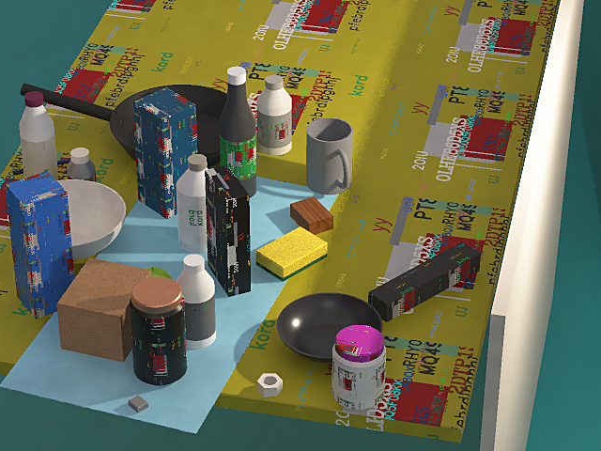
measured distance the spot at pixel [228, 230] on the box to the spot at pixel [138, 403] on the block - 0.31 m
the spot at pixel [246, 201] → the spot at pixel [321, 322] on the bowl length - 0.22 m
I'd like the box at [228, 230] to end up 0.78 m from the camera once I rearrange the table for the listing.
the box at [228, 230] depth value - 2.73 m
